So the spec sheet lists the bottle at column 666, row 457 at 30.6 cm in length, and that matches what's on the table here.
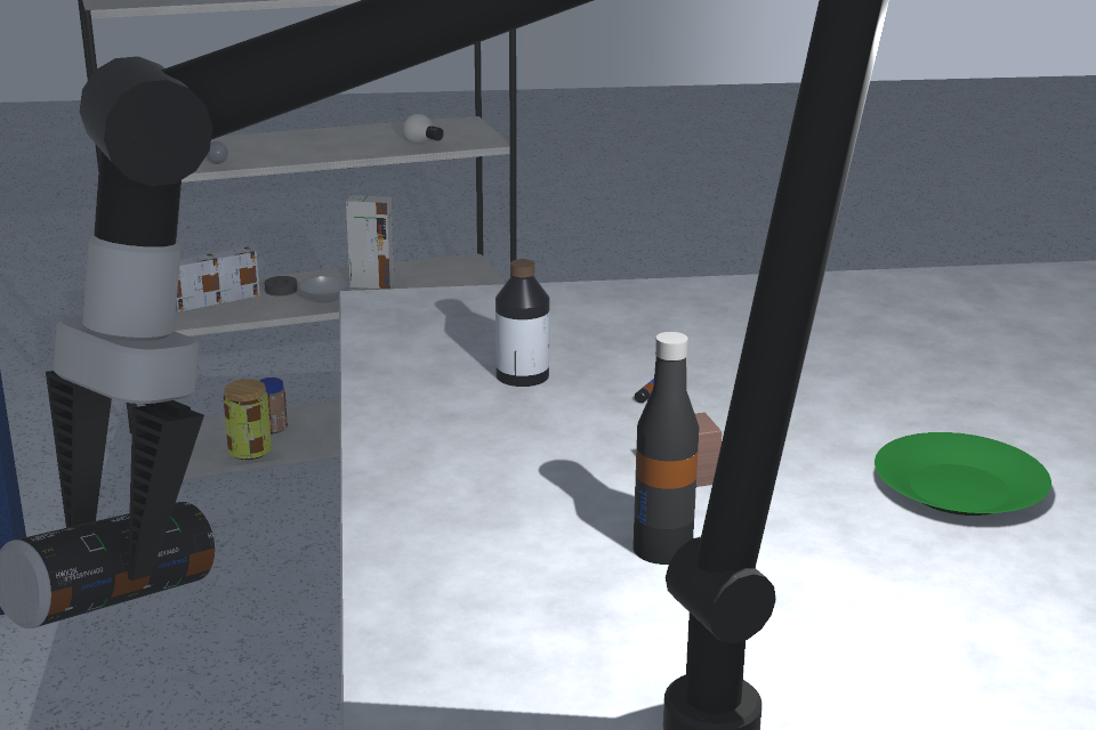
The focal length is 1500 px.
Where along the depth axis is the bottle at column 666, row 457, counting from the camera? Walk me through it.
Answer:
True span = 30.6 cm, as given
Edge pixels: (663, 564), (671, 332)
Span in the image = √((671 - 663)² + (564 - 332)²) = 232 px
Depth = focal length · true span / span in the image = 1500 · 30.6 / 232 = 197.8 cm
